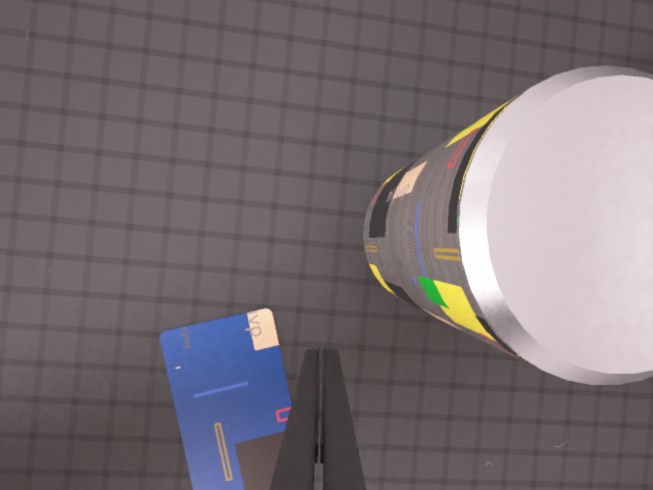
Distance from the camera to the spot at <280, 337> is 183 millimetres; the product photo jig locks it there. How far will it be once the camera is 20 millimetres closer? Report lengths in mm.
163 millimetres

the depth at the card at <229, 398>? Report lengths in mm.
180 millimetres

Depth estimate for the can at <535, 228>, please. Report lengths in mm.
79 millimetres

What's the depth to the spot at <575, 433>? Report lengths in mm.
201 millimetres

